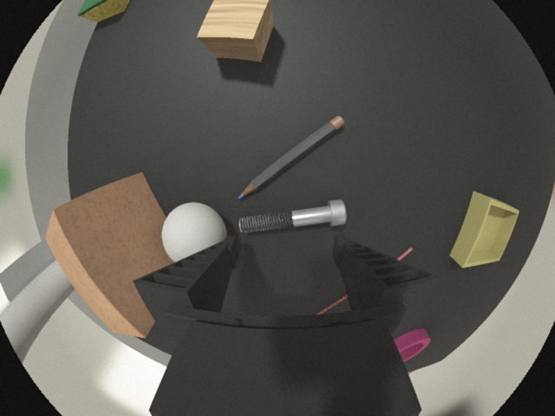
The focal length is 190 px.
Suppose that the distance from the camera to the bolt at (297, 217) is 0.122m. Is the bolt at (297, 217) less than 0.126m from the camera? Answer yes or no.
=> Yes.
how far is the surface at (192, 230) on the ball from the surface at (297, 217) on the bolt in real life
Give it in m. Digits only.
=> 0.067
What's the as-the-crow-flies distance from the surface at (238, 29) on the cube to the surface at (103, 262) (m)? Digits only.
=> 0.15
